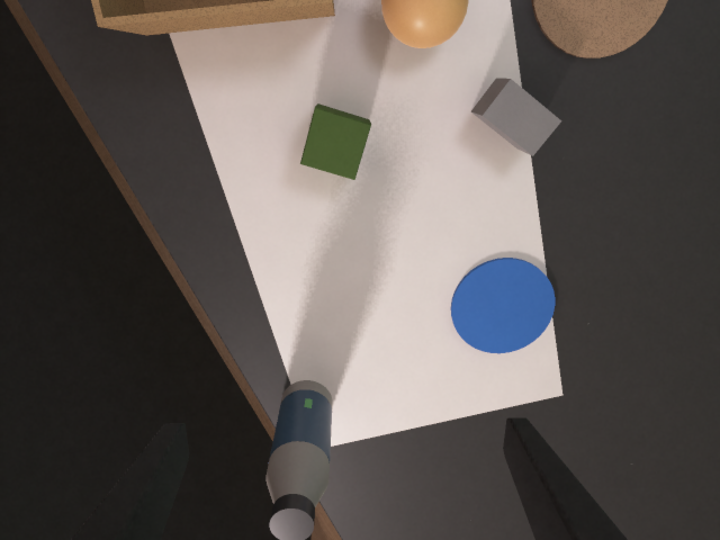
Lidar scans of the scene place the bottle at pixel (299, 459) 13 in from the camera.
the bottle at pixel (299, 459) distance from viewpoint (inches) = 13
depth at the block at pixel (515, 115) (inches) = 12.4
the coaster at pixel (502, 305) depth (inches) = 15.3
